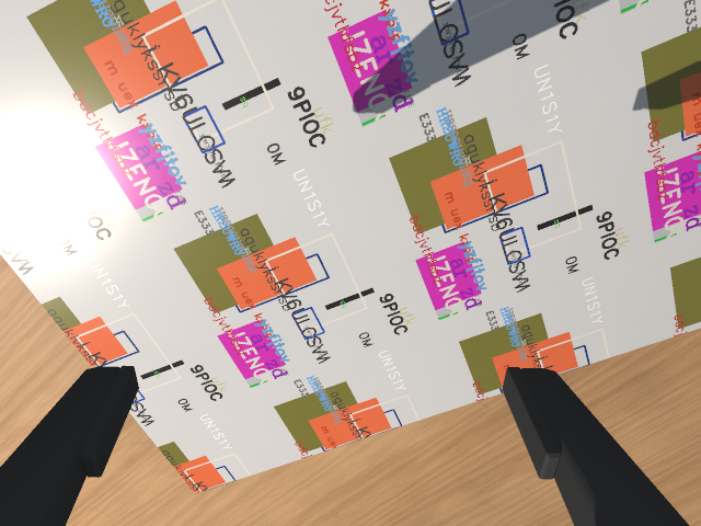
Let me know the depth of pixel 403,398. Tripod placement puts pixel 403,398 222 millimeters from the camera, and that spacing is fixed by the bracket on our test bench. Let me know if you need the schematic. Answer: 222 millimeters
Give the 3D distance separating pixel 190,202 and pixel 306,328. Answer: around 65 millimeters
